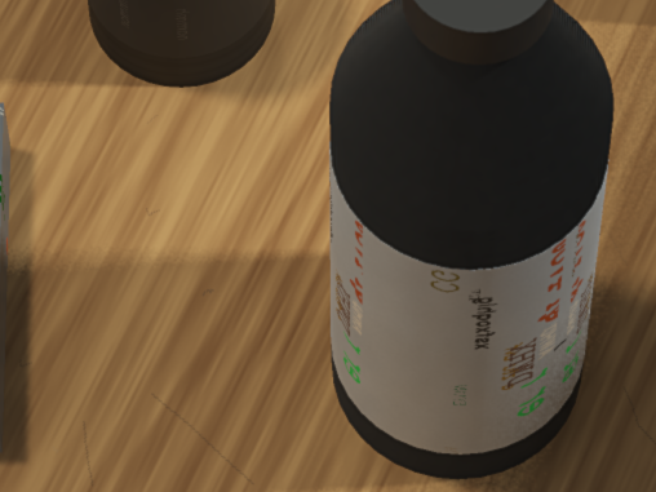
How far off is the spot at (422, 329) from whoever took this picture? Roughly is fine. Around 35 inches.
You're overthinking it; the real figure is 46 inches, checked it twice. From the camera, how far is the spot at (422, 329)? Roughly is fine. The stated value is 46 inches.
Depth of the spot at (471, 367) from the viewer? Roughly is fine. It's 47 inches away.
